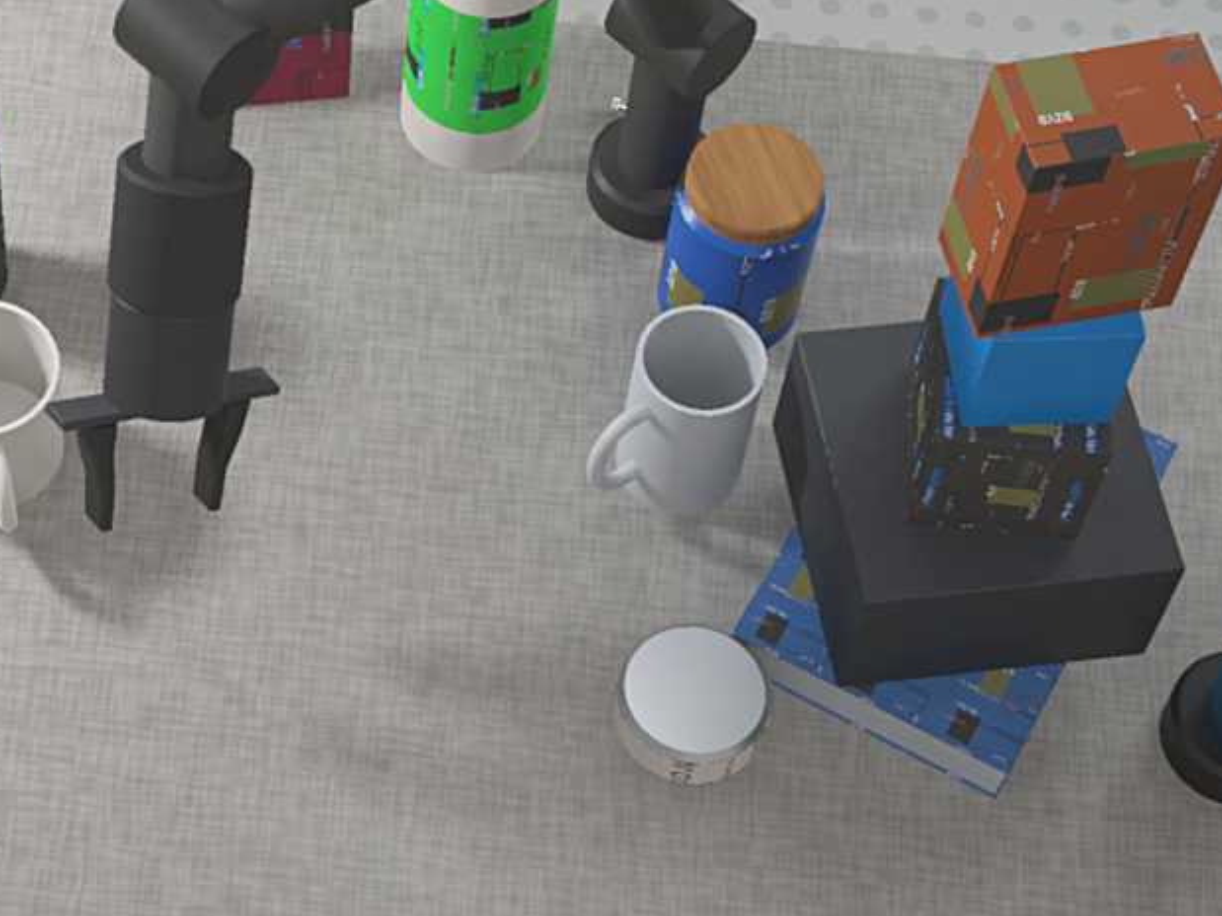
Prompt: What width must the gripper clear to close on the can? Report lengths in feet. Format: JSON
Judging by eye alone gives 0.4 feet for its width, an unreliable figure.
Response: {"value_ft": 0.3}

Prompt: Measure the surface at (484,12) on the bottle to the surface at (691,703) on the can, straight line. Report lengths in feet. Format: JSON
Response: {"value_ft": 1.4}

